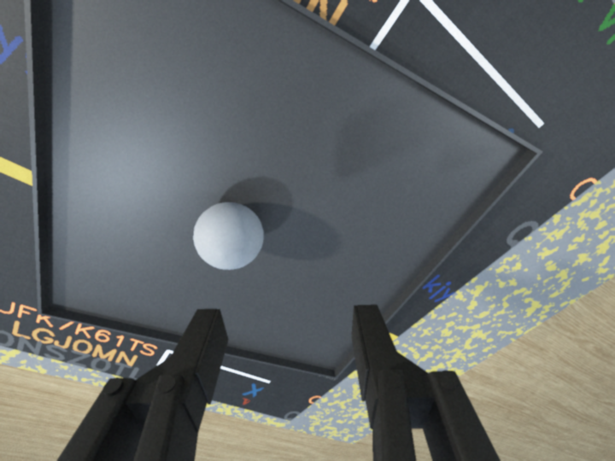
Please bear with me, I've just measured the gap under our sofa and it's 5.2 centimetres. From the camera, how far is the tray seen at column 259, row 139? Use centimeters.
15.6 cm
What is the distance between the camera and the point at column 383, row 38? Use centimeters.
13.7 cm
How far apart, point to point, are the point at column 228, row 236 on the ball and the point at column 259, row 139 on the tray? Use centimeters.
5.7 cm
